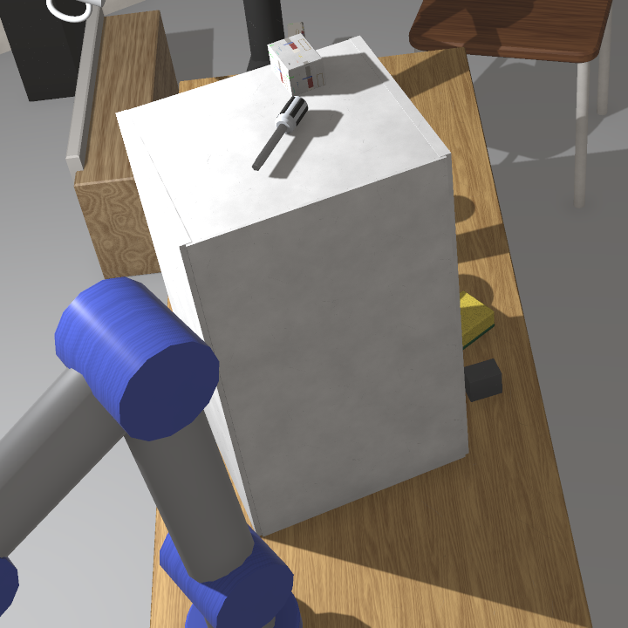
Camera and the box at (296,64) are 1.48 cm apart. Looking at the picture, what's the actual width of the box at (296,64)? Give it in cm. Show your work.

1.48 cm can't be right, so I'll go by the picture.
Depth ≈ 147.9 cm
Endpoints: (274, 72), (319, 56)
Size in pixels = sqrt((319 - 274)^2 + (72 - 56)^2) = 48 px
Focal length ≈ 1280 px
Physical size = depth * size in pixels / focal length = 147.9 * 48 / 1280 = 5.5 cm
